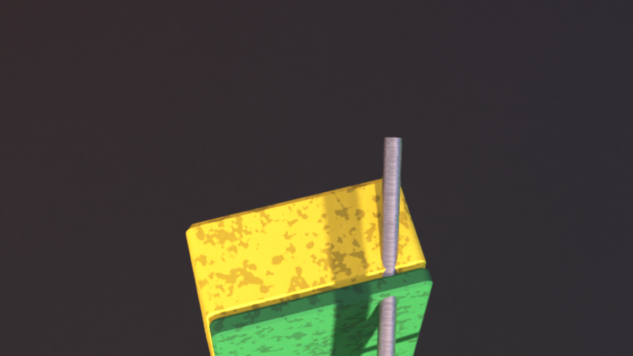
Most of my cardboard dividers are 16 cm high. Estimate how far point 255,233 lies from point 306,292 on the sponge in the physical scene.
Estimated: 2.5 cm.
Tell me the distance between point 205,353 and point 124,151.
I'd say 30.6 cm.
